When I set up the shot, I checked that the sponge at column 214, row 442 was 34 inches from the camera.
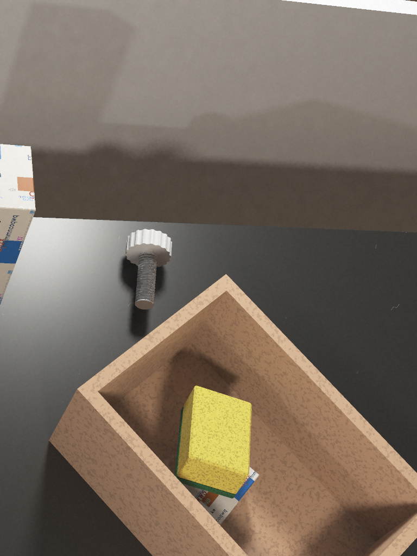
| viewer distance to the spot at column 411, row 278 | 42.8 inches |
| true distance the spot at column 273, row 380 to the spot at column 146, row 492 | 5.6 inches |
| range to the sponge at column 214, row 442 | 34 inches |
